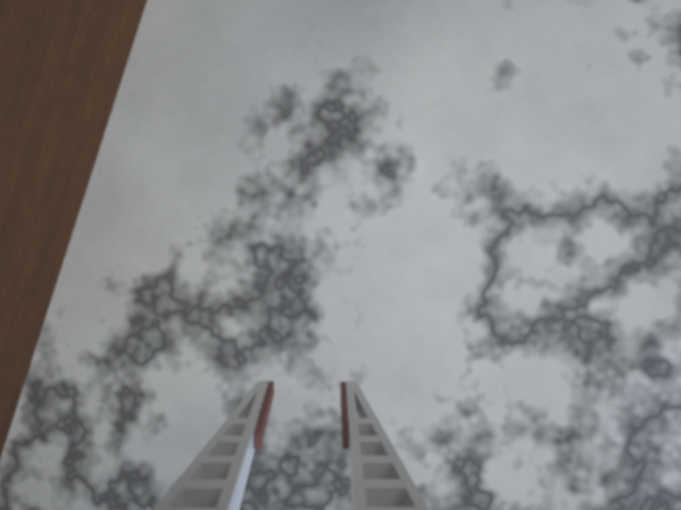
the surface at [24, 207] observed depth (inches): 42.5
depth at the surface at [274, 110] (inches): 9
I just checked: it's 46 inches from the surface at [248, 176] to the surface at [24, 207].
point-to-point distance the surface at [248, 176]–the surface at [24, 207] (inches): 46
